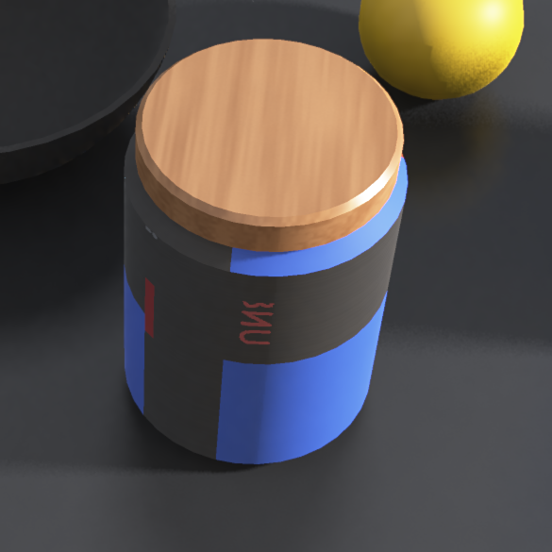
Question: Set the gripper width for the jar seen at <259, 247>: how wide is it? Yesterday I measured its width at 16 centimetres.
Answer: 16 centimetres

